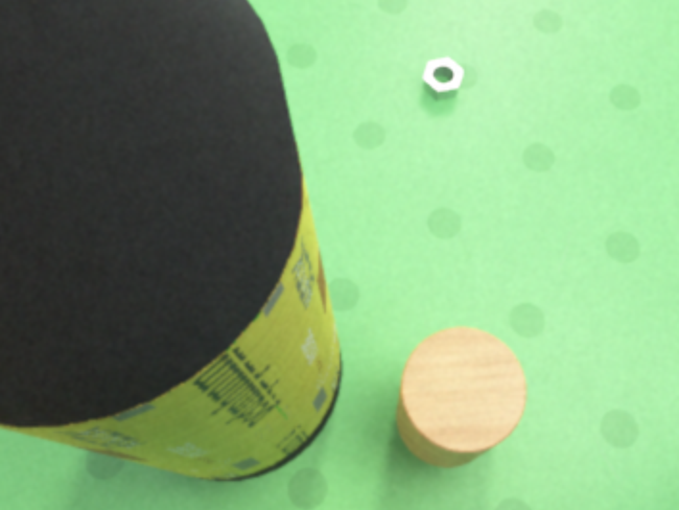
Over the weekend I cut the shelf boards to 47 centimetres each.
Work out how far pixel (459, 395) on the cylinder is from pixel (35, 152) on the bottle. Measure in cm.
It's about 12.6 centimetres.
